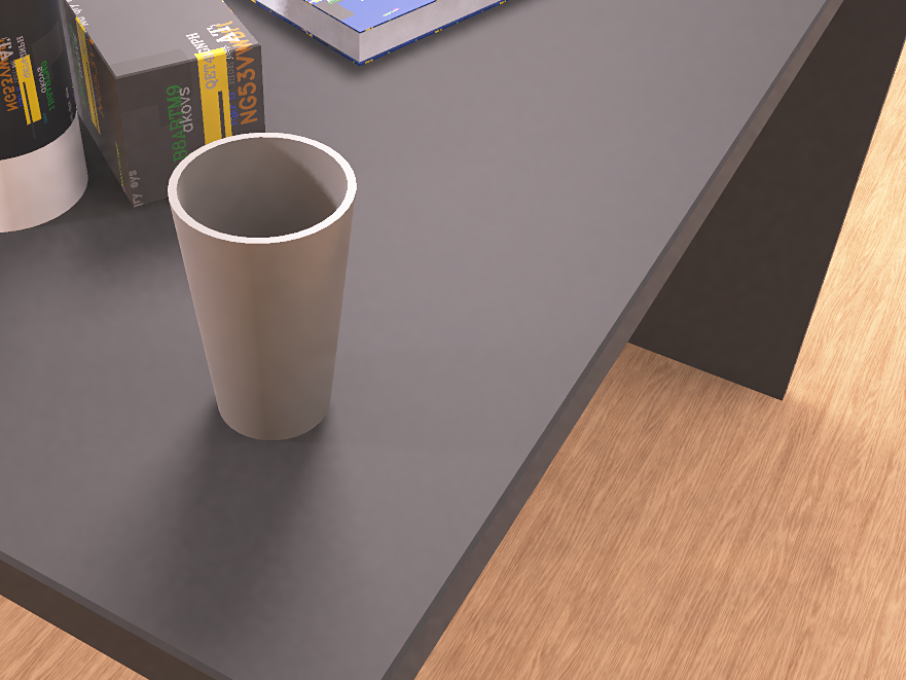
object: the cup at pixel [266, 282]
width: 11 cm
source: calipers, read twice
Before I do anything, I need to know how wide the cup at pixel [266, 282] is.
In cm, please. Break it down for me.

True size = 11.0 cm (your figure)
There's nothing to calculate: the width is 11.0 cm.
